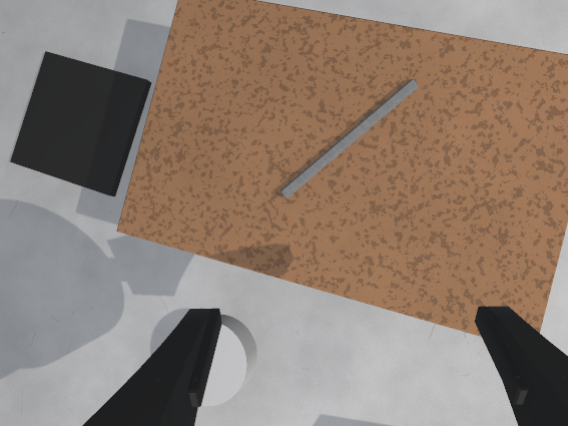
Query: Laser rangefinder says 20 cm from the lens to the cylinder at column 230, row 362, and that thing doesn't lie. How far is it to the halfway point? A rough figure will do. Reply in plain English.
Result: Going by the figure you gave, it's 10 cm.
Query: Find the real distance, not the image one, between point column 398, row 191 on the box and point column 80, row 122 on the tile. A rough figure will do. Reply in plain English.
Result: 18 cm
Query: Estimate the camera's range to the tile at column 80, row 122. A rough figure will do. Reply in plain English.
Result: It's 24 cm away.
